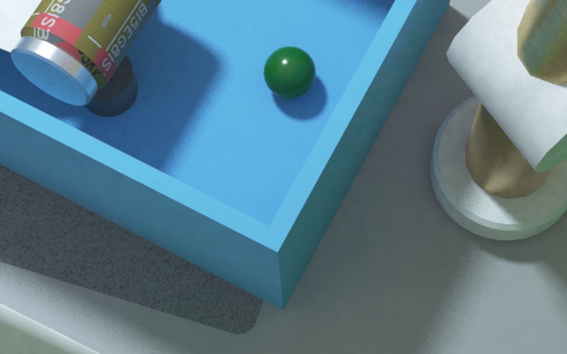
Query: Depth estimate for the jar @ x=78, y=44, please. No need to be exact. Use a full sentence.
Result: The camera is separated from the jar @ x=78, y=44 by 36 inches.
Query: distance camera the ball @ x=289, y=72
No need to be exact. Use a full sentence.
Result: Relative to the camera, the ball @ x=289, y=72 sits at a depth of 39 inches.
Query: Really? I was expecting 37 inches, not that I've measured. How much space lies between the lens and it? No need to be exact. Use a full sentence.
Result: The distance from the camera to the ball @ x=289, y=72 is 39 inches.
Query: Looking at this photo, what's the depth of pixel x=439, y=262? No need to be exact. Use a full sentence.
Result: Pixel x=439, y=262 is at a depth of 39 inches.
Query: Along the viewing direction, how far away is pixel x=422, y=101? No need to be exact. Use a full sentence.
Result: The camera depth at pixel x=422, y=101 is 41 inches.
